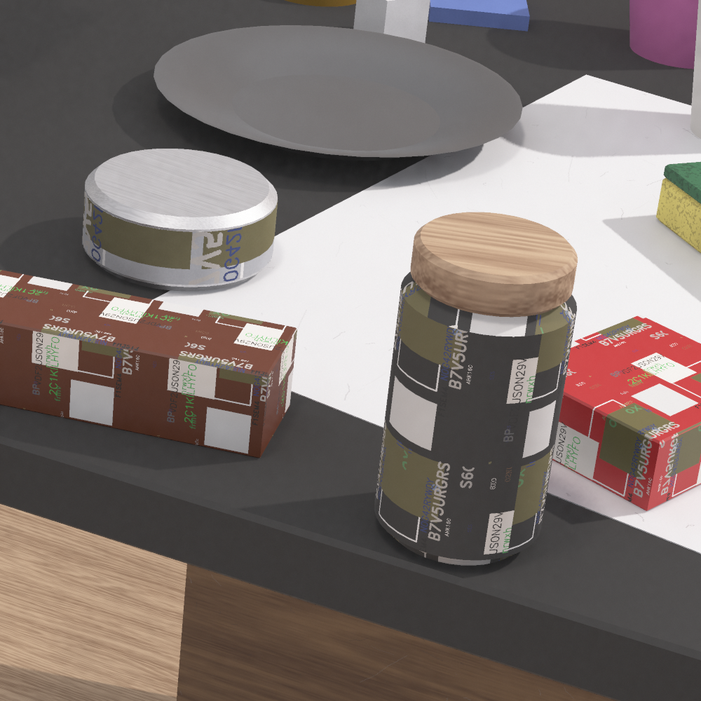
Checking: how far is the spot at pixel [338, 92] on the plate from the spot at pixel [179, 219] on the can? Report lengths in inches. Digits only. 10.6
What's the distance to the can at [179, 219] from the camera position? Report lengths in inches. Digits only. 35.8
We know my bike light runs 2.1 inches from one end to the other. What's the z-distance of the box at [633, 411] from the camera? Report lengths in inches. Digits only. 31.7
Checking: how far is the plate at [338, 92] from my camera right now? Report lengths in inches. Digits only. 45.5
